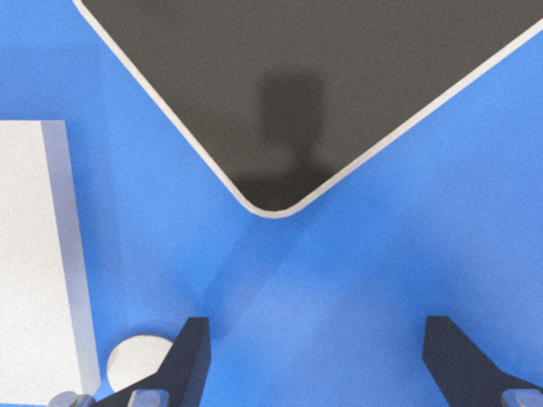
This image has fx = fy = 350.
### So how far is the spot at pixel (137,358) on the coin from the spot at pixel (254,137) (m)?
0.07

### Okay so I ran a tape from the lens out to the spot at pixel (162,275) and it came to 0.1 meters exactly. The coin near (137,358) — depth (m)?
0.1

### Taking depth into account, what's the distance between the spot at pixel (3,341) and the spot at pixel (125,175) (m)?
0.06

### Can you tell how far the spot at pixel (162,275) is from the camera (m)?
0.1

